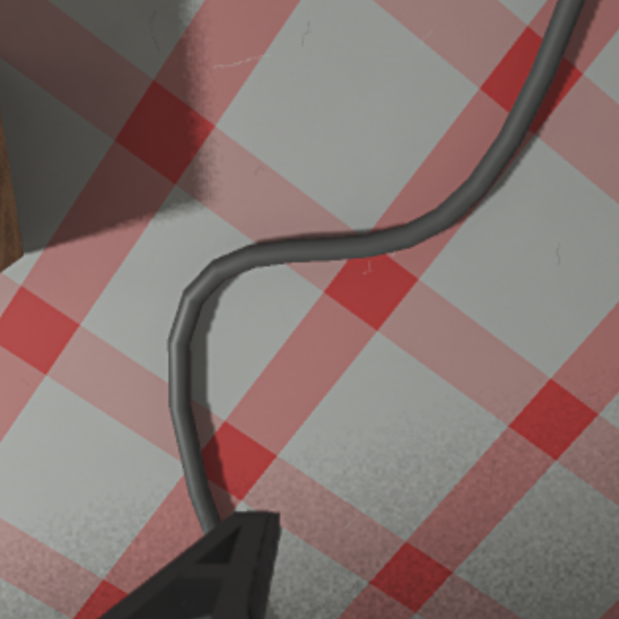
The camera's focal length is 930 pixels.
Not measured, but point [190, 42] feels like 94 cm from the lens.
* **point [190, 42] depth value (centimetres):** 21
